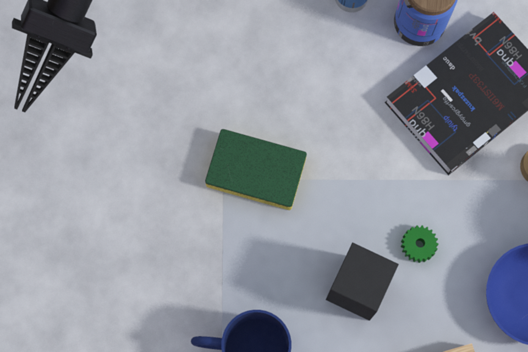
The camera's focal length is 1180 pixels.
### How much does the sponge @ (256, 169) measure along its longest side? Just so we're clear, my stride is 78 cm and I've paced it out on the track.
about 11 cm

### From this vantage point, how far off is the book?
about 145 cm

